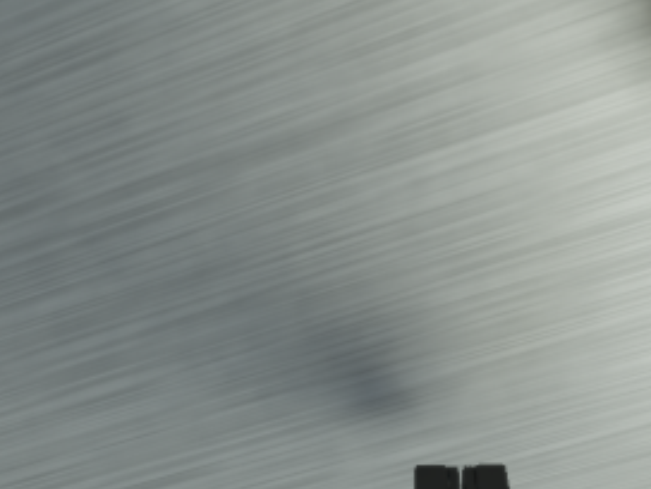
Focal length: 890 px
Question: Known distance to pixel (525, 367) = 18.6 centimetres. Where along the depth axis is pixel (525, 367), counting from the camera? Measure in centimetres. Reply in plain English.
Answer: Pixel (525, 367) has a depth from the camera of 18.6 centimetres.

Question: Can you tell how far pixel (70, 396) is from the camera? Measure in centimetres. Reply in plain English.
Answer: The camera is separated from pixel (70, 396) by 20.2 centimetres.

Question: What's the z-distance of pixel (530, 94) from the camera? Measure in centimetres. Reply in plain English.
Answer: The scene depth at pixel (530, 94) is 16.2 centimetres.

